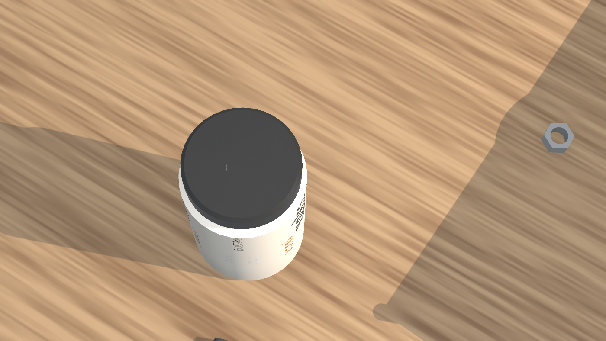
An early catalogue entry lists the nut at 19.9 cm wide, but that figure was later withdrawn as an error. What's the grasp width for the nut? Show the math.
Depth ≈ 63.1 cm
Opposite edges: (546, 130), (569, 144)
Size in pixels = sqrt((569 - 546)^2 + (144 - 130)^2) = 27 px
Focal length ≈ 1050 px
True size = depth * size in pixels / focal length = 63.1 * 27 / 1050 = 1.6 cm
